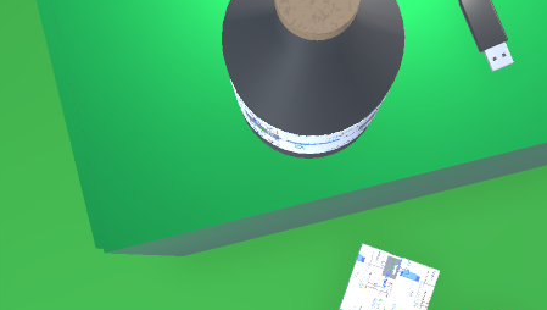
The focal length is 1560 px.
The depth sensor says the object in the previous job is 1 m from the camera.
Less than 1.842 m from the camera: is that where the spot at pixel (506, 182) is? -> Yes.
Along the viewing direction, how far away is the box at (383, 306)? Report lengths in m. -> It's about 1.401 m away.
